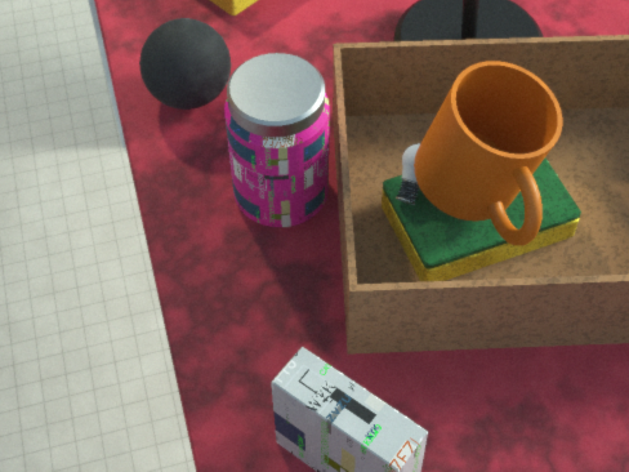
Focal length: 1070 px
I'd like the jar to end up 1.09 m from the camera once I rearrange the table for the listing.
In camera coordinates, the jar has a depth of 0.66 m.
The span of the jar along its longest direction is 0.12 m.
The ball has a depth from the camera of 0.75 m.
